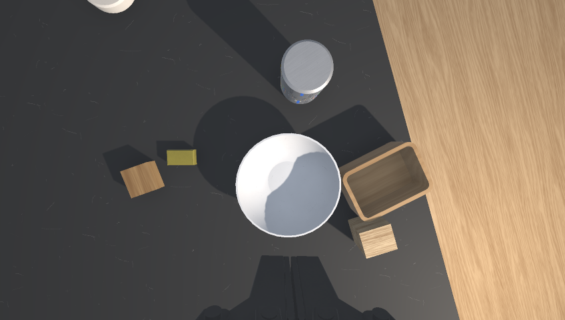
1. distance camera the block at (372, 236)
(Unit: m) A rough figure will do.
Approx. 0.4 meters
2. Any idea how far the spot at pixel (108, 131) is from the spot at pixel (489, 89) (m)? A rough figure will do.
Approx. 1.71 meters
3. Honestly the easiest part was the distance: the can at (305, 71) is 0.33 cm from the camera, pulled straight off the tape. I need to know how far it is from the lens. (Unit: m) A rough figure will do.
That 0.33 cm doesn't fit this picture. I'd estimate 0.33 meters.
